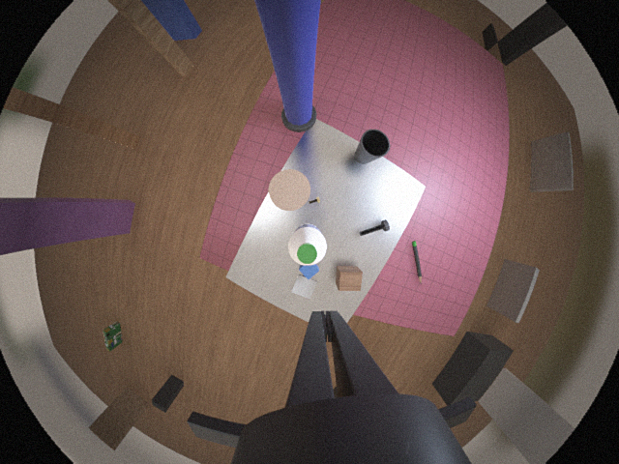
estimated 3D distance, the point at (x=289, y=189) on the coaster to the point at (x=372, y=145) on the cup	0.231 meters.
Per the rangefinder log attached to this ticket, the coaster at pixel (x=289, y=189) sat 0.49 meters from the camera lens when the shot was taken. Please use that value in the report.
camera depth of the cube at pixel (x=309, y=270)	0.477 meters.
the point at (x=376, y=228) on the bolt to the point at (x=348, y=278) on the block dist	0.141 meters.
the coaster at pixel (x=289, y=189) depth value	0.49 meters.
